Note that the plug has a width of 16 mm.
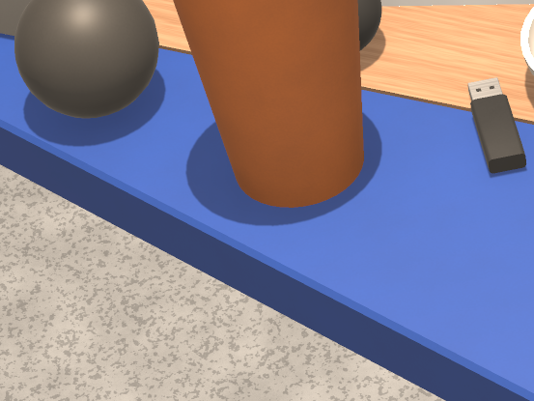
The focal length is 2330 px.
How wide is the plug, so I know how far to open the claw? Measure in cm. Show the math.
True size: about 1.6 cm (as stated)
Answer: 1.6 cm
